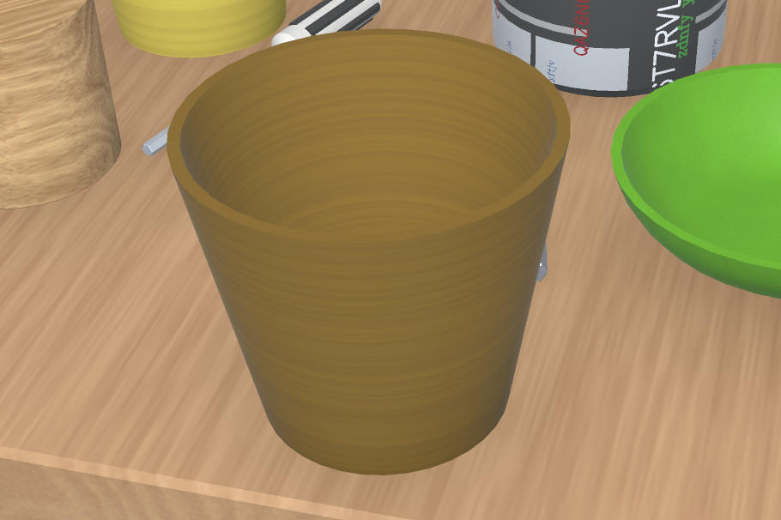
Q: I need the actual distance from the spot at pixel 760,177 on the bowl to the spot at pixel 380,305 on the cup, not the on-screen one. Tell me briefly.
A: 0.178 meters or so.
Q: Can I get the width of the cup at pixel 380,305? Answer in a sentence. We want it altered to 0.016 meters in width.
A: I'd estimate 0.082 meters.
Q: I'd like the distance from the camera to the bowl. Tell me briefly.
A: Close to 0.443 meters.
